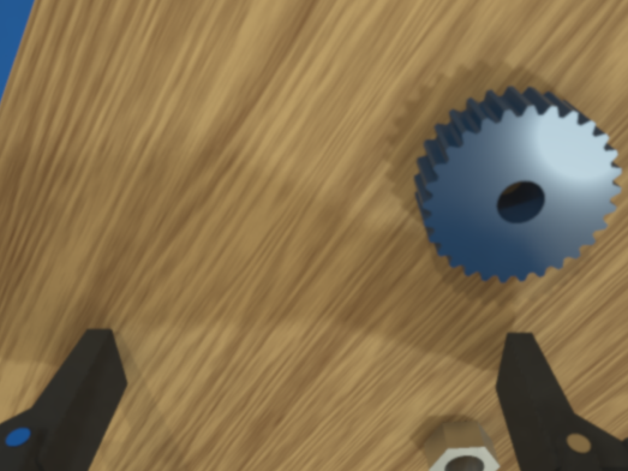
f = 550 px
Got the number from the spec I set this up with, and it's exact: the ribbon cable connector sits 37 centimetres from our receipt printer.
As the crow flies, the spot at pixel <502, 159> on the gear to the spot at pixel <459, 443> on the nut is 9.5 centimetres.
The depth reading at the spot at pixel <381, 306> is 14.9 centimetres.
